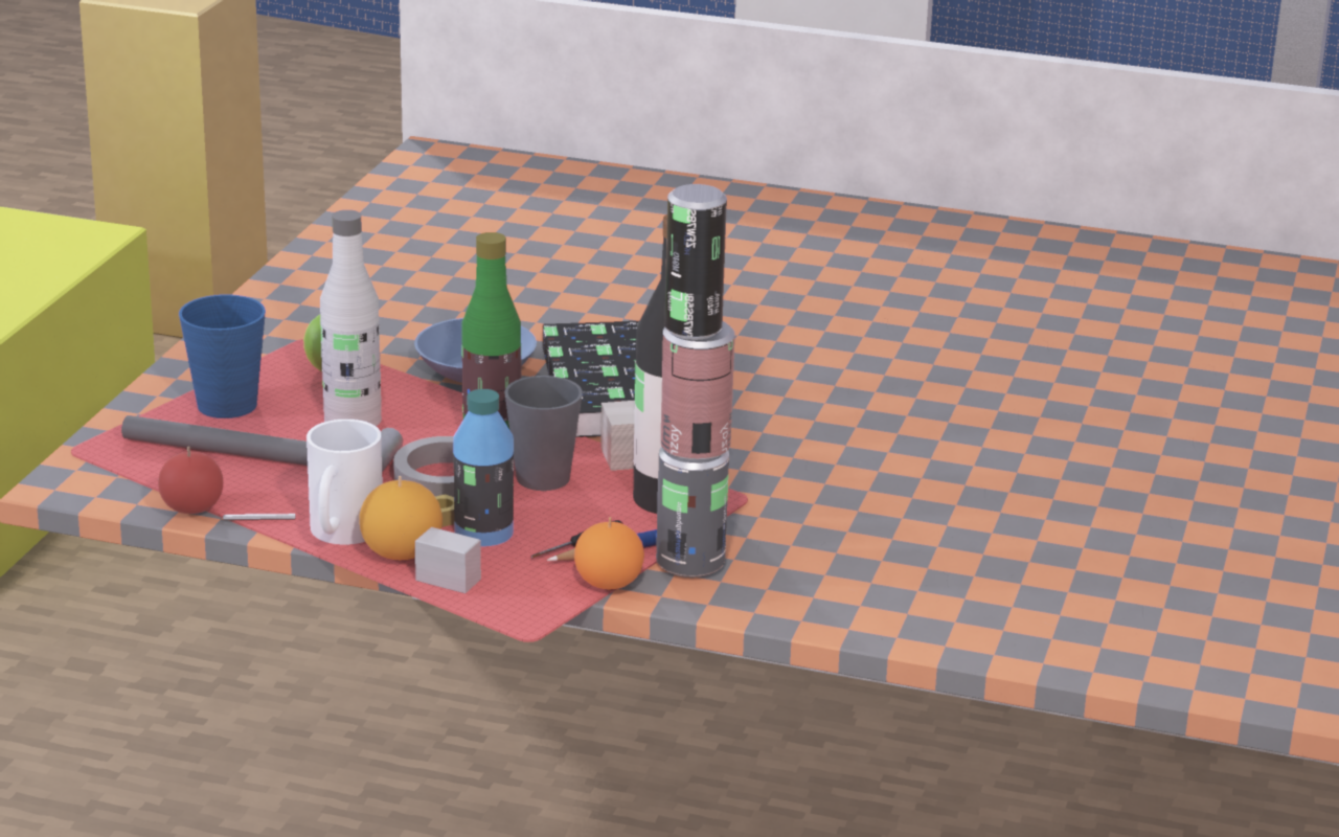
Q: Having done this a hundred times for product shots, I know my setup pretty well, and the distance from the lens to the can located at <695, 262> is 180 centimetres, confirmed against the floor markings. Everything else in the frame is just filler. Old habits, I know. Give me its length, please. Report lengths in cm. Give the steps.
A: Depth ≈ 180.0 cm (your figure)
Edge pixels: (692, 339), (697, 184)
Apparent size = sqrt((697 - 692)^2 + (339 - 184)^2) = 155 px
Focal length ≈ 2700 px
True size = depth * apparent size / focal length = 180.0 * 155 / 2700 = 10.3 cm
